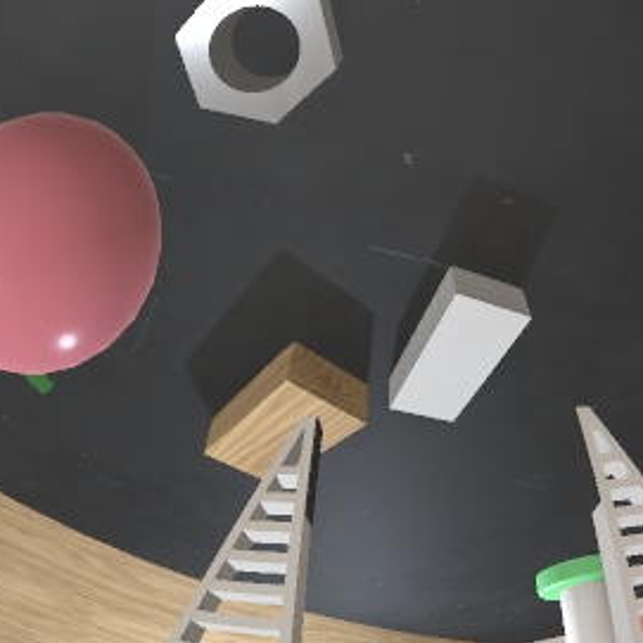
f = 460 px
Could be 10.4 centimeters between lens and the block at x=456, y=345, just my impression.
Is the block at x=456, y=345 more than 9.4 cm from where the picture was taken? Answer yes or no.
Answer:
Yes.
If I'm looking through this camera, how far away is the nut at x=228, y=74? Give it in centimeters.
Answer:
9.7
